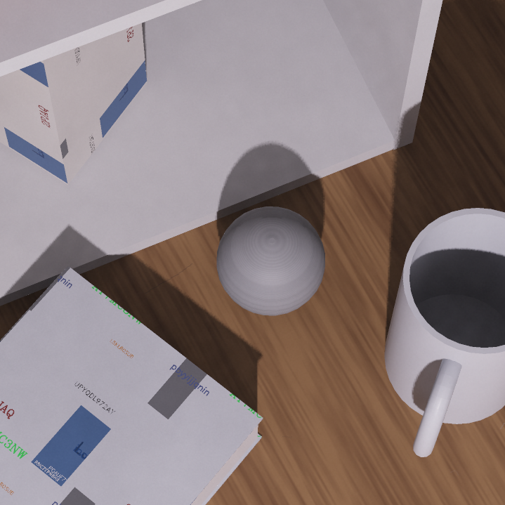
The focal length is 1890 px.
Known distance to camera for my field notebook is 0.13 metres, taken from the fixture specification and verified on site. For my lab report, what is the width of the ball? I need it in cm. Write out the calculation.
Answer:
Distance from the camera ≈ 96.9 cm
Edges: (217, 260), (324, 260)
Size in pixels = 324 - 217 = 107 px
True size = distance from the camera × size in pixels / focal length = 96.9 × 107 / 1890 = 5.5 cm
